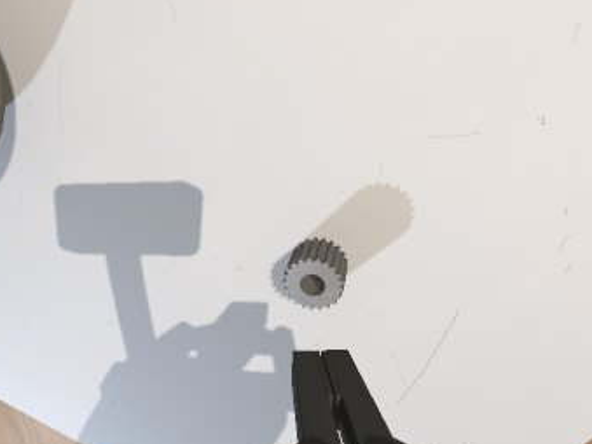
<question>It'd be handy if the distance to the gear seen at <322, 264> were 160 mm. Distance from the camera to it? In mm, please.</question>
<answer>Looks like 196 mm.</answer>
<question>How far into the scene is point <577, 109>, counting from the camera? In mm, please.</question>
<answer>That's 177 mm.</answer>
